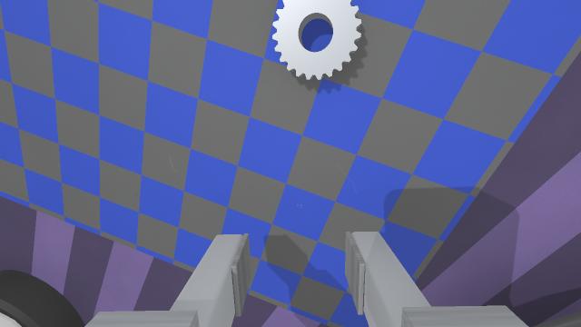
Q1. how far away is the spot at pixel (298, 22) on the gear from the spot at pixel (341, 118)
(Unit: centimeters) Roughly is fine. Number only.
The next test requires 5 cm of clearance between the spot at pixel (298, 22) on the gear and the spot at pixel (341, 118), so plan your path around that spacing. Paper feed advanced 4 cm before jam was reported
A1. 4

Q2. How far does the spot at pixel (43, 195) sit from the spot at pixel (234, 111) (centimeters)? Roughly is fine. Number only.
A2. 14

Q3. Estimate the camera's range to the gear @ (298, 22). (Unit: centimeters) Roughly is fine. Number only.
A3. 8

